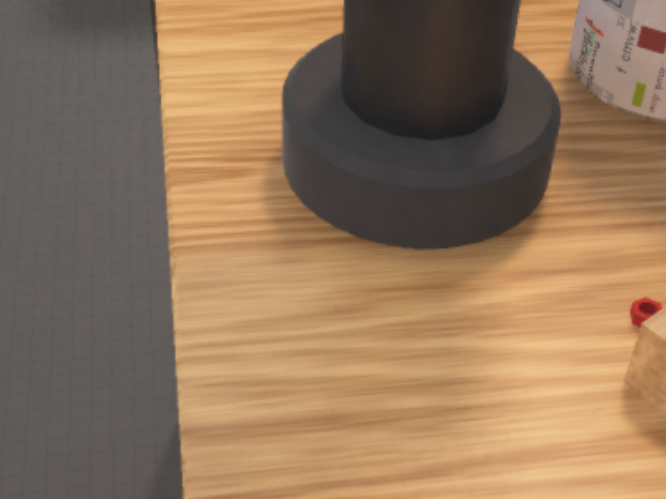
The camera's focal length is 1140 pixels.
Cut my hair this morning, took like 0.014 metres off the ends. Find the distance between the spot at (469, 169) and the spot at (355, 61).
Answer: around 0.053 metres
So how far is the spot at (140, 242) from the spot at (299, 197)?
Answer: around 0.964 metres
